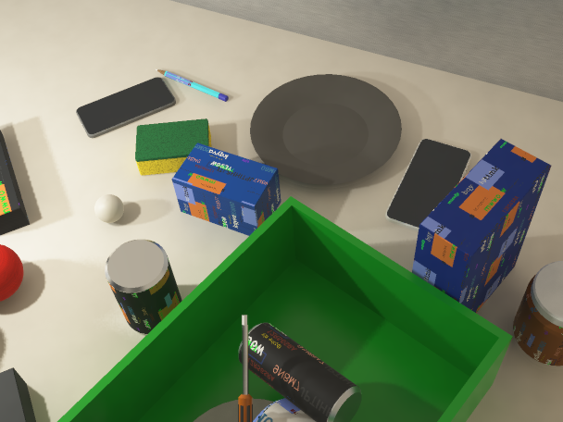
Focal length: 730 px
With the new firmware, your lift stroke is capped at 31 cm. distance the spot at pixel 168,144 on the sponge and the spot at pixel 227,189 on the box 15.3 cm
